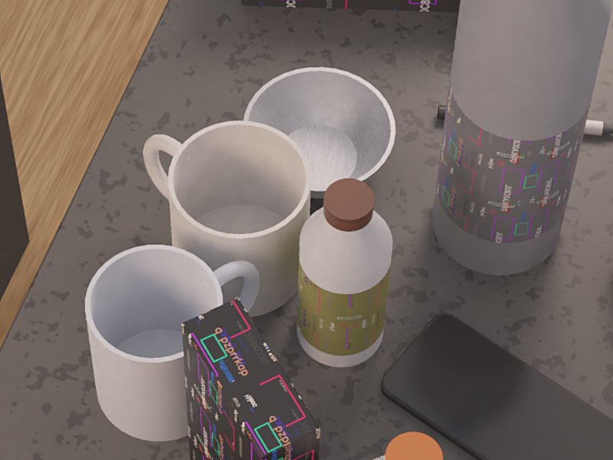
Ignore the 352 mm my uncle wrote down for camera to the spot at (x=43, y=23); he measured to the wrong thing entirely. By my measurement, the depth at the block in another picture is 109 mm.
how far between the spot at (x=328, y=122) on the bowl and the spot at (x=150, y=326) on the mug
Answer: 205 mm.
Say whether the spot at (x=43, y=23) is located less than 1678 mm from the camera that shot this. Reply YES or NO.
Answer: NO.
